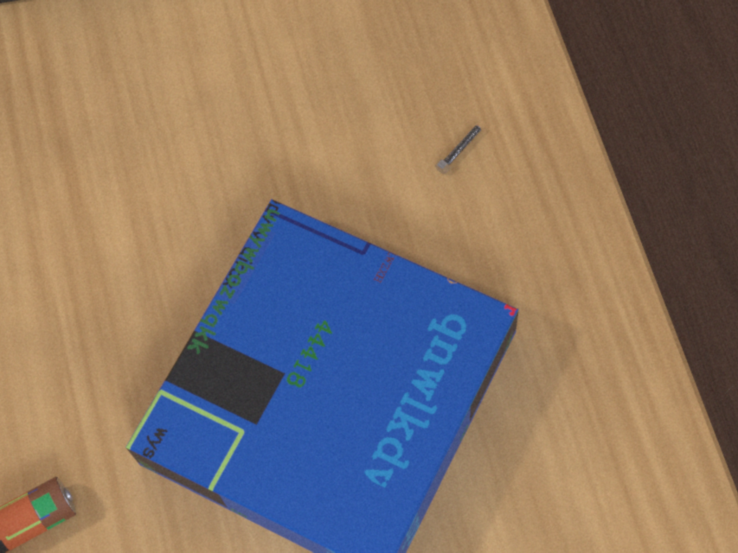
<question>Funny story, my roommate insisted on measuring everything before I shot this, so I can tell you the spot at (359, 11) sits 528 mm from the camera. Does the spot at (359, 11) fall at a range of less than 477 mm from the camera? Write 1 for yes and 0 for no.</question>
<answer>0</answer>
